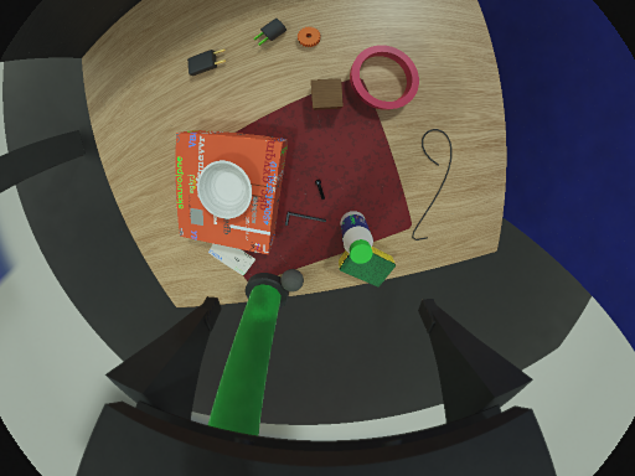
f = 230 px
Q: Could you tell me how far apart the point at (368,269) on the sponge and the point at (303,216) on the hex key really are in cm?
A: 14.6 cm
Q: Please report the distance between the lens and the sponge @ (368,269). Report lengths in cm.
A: 38.7 cm
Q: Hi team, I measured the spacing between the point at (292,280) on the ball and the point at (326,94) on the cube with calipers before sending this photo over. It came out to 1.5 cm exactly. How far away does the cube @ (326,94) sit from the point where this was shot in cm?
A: 25 cm
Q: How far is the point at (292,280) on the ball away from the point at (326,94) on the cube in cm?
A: It looks closer to 30.1 cm, so I'd double-check that 1.5 cm.
